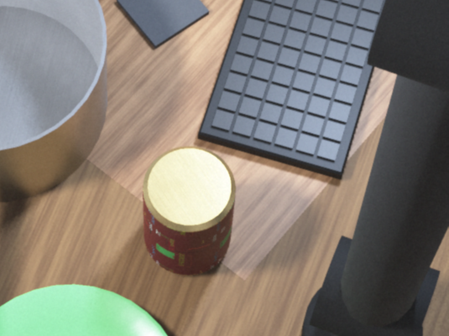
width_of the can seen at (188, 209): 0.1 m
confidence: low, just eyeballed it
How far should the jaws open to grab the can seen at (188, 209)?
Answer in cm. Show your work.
Distance ≈ 131.4 cm
Endpoints: (143, 210), (233, 210)
Size in pixels = 233 − 143 = 90 px
Focal length ≈ 1650 px
True size = distance × size in pixels / focal length = 131.4 × 90 / 1650 = 7.2 cm
